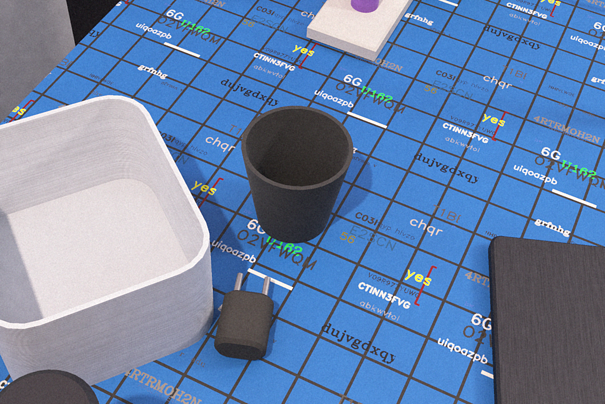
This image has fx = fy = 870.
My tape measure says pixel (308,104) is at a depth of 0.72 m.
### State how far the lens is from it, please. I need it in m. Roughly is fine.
0.72 m

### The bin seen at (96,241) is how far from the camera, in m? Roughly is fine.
0.62 m

